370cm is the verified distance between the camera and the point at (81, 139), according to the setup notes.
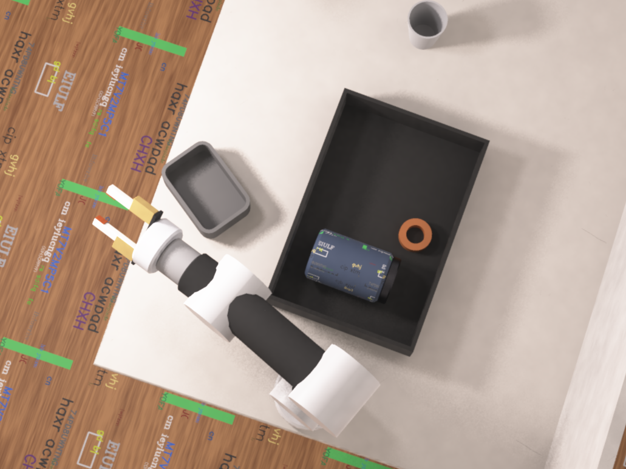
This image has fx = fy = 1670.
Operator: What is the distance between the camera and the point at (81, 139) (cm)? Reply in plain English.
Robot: Seen from the camera, the point at (81, 139) lies at a depth of 370cm.
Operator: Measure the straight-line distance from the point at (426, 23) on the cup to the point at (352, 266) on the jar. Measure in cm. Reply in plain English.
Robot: In the real scene, the point at (426, 23) on the cup and the point at (352, 266) on the jar are separated by 47cm, point to point.
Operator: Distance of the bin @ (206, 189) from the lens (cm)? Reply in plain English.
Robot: The scene depth at the bin @ (206, 189) is 286cm.
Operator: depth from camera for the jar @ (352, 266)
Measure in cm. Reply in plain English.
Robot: Along the camera's viewing axis, the jar @ (352, 266) is 275cm out.
